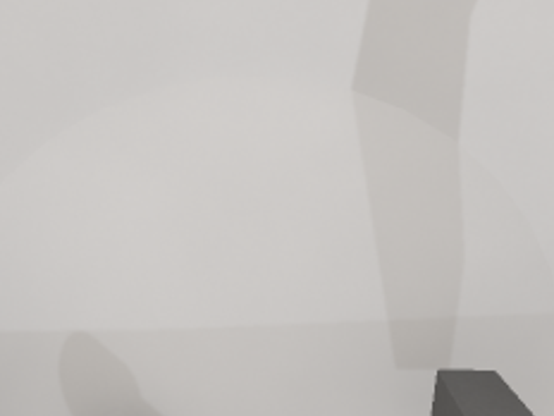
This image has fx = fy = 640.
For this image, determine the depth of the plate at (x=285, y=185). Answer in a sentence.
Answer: It's roughly 109 mm from the lens.
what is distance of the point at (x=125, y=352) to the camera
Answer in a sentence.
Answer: It's 116 mm away.
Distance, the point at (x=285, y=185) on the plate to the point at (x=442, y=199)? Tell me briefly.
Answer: approx 26 mm
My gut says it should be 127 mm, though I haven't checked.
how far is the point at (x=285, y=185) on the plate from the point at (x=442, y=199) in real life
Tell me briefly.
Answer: Roughly 26 mm.
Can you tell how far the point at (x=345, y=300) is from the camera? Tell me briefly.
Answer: Approximately 117 mm.
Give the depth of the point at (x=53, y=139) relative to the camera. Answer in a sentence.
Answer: The camera is 101 mm from the point at (x=53, y=139).
